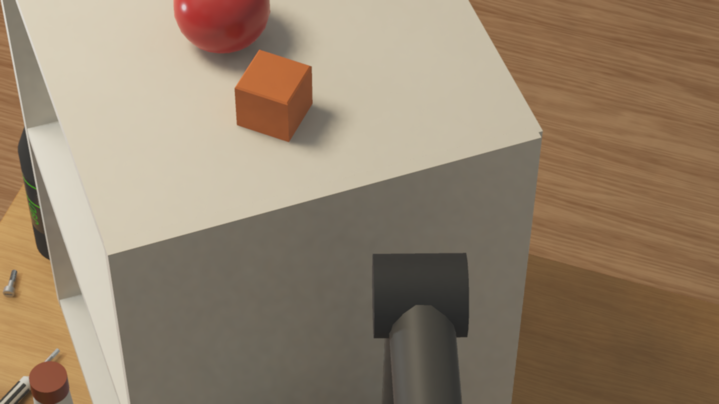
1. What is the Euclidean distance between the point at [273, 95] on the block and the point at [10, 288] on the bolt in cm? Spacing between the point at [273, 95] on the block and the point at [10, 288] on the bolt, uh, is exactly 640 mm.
64 cm
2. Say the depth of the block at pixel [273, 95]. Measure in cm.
About 129.9 cm
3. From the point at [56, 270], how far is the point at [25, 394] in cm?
About 11.9 cm
